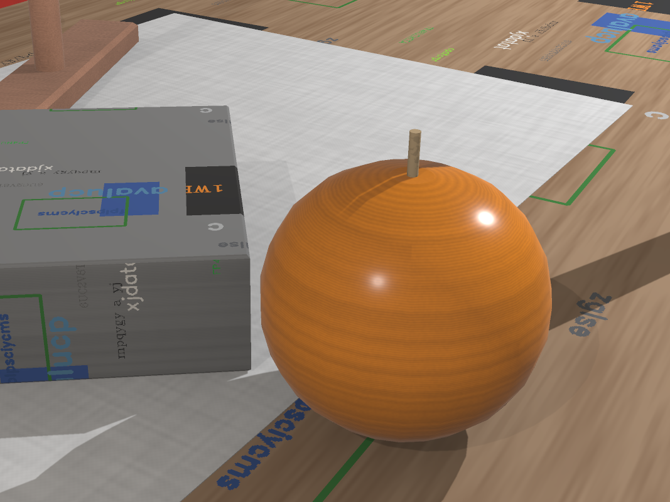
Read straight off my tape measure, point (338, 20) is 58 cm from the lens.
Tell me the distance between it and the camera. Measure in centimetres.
58 cm
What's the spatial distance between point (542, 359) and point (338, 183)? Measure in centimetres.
8.4 cm
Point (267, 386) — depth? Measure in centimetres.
26.4 cm
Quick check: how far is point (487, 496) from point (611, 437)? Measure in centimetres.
3.9 cm
